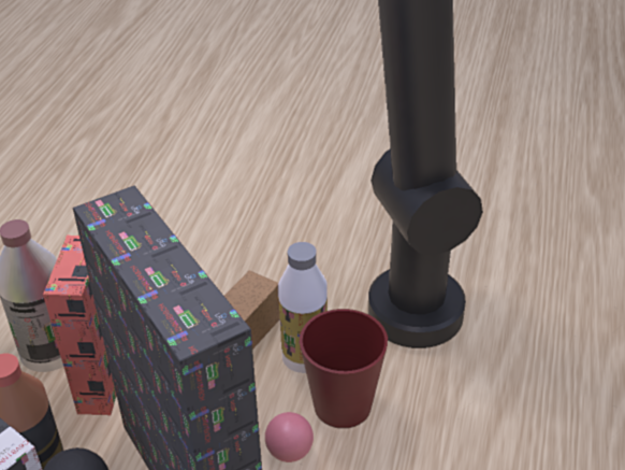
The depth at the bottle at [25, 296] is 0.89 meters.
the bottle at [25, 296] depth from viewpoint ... 0.89 meters
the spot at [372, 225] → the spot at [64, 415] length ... 0.44 meters
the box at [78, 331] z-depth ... 0.84 meters
